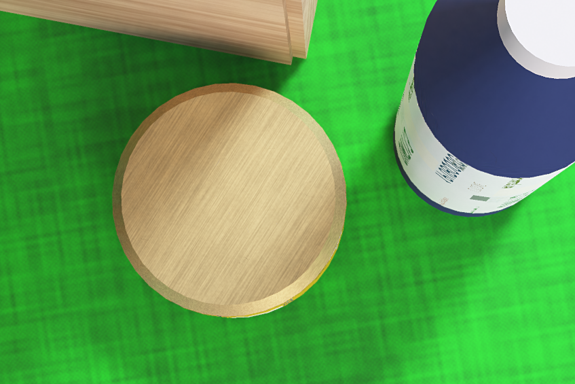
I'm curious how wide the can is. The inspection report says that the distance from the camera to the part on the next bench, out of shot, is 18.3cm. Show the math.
Depth ~ 43.0 cm
Opposite edges: (113, 184), (344, 215)
Apparent size = sqrt((344 - 113)**2 + (215 - 184)**2) = 233 px
Focal length ~ 1190 px
True size = depth * apparent size / focal length = 43.0 * 233 / 1190 = 8.4 cm
